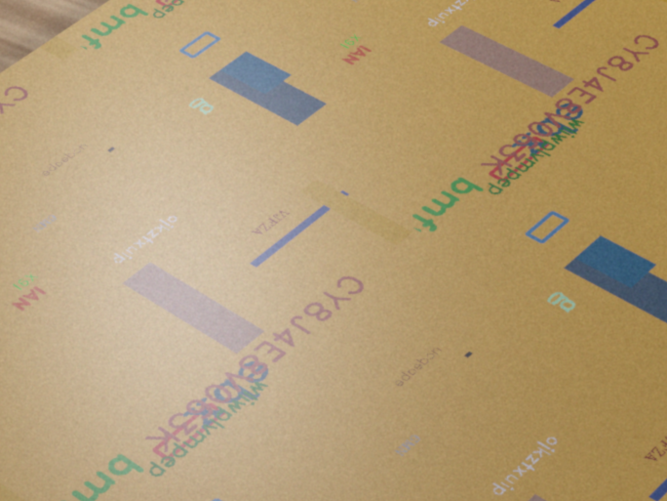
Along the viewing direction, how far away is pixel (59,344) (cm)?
39.6 centimetres
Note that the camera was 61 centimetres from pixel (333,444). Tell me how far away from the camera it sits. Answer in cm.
61 centimetres
